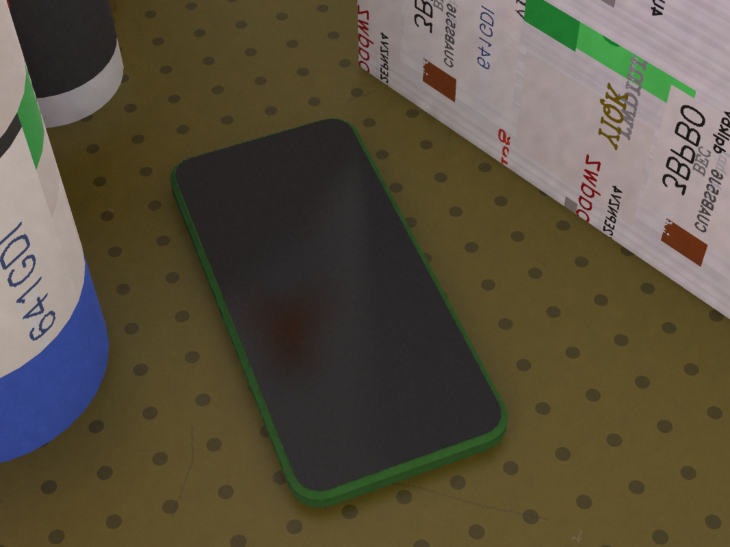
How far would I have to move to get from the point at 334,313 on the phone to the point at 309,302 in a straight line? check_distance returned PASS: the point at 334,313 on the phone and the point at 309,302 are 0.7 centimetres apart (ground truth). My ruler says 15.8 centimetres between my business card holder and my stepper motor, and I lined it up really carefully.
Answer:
0.7 centimetres
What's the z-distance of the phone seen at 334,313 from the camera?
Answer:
30 centimetres
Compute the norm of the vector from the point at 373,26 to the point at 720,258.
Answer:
11.5 centimetres
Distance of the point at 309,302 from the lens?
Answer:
30.2 centimetres
